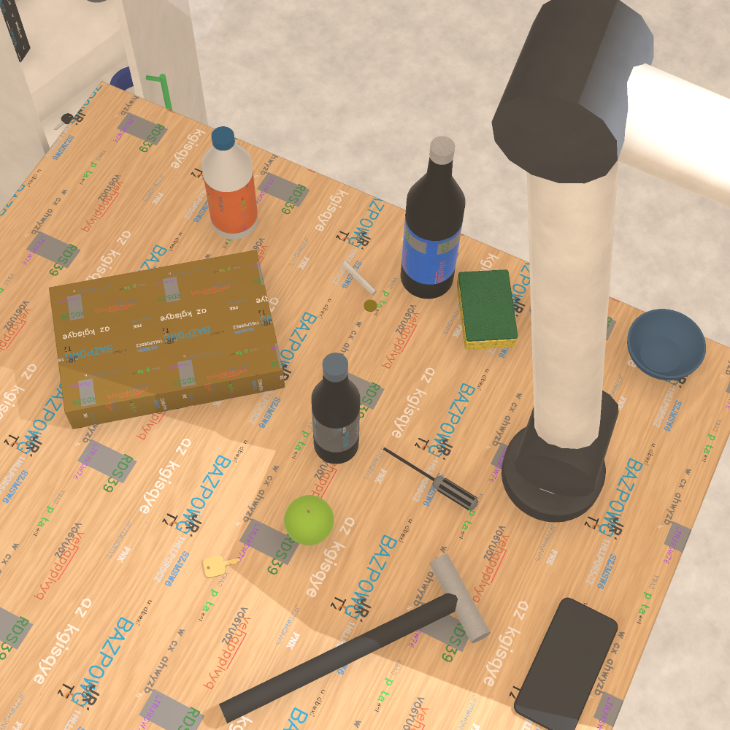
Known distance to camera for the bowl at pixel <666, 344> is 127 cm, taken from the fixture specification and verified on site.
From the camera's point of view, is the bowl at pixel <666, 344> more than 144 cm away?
Nope.
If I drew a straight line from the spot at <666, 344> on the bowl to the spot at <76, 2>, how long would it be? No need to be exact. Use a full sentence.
In the real scene, the spot at <666, 344> on the bowl and the spot at <76, 2> are separated by 98 cm, point to point.
